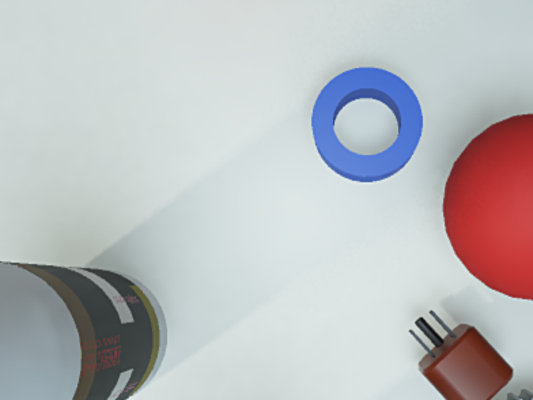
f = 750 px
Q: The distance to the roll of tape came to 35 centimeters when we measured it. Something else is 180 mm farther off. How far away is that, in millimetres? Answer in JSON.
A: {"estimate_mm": 530}
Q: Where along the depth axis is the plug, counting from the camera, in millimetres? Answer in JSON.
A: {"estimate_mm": 319}
